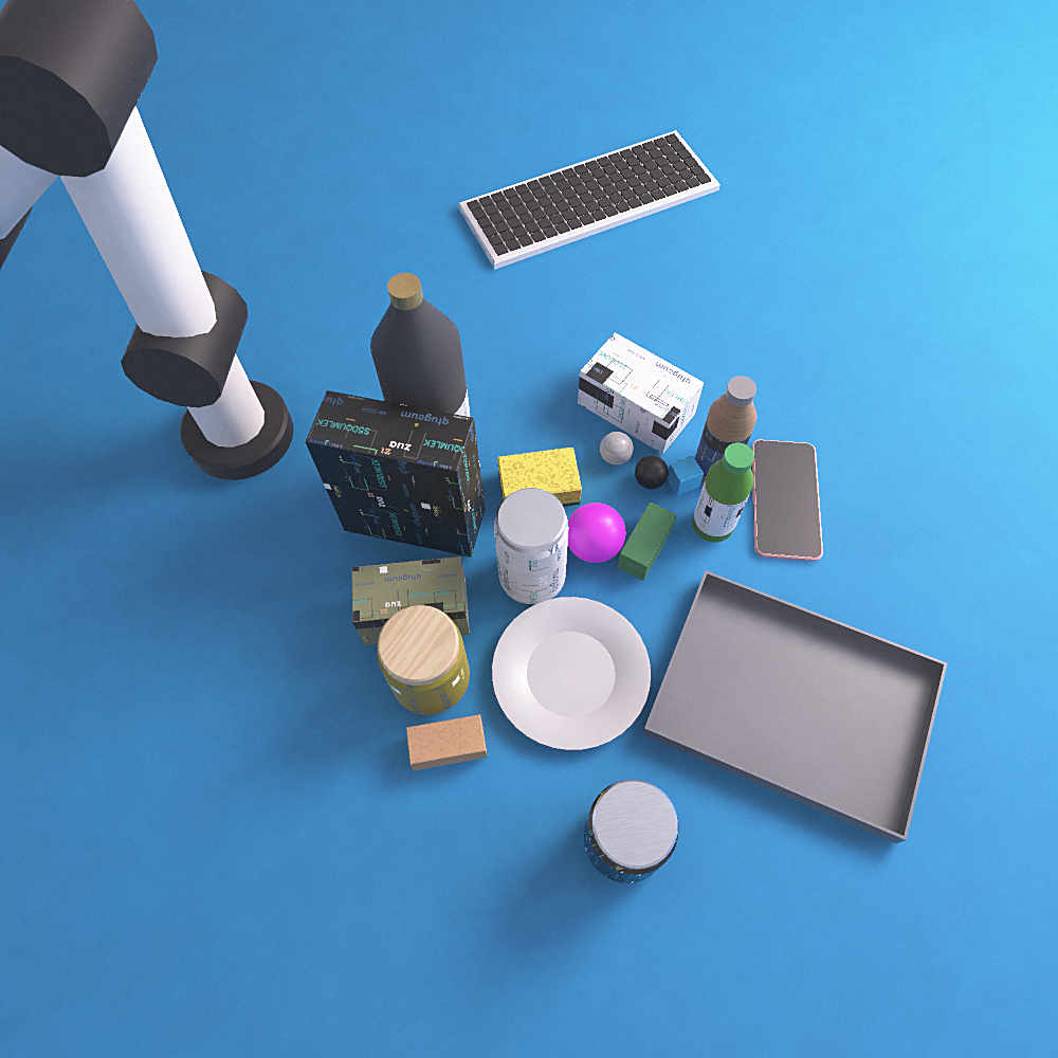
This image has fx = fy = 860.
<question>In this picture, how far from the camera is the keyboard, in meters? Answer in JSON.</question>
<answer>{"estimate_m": 1.228}</answer>
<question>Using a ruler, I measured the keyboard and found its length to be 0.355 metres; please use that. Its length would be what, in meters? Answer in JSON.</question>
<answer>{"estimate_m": 0.355}</answer>
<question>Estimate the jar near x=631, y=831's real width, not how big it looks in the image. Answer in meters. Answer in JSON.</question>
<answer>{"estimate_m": 0.082}</answer>
